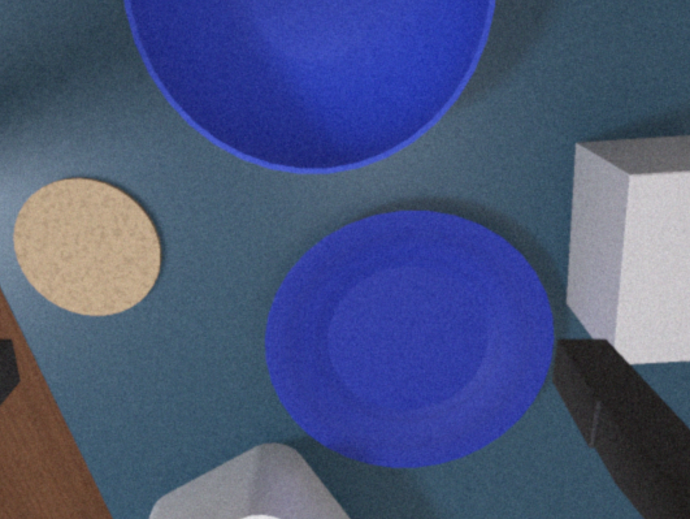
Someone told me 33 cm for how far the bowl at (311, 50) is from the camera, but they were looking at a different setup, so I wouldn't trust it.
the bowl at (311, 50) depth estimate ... 40 cm
